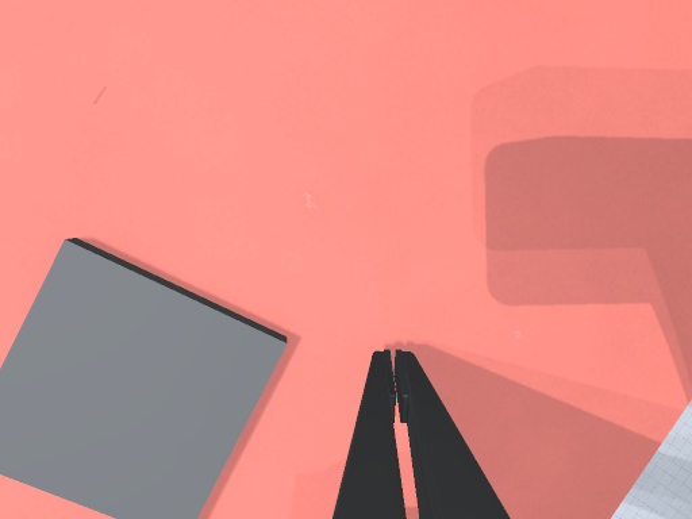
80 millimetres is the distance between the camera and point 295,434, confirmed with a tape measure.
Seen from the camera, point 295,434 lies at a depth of 80 millimetres.
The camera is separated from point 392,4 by 76 millimetres.
